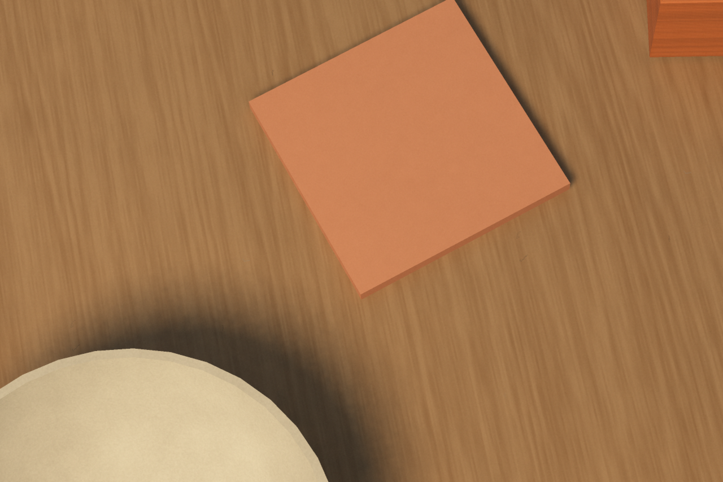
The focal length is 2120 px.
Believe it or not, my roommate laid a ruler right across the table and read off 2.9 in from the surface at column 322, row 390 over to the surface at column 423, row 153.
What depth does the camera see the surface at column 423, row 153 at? 23.5 in
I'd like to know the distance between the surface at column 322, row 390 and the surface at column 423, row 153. 2.9 in
